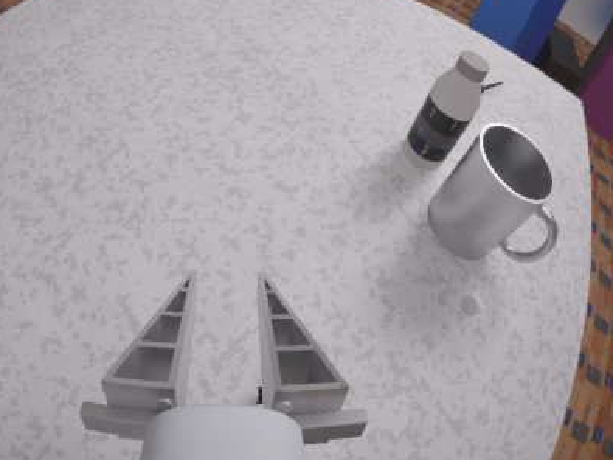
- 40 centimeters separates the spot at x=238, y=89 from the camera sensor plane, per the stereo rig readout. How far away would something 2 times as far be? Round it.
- 80 centimeters
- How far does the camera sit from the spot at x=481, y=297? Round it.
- 34 centimeters
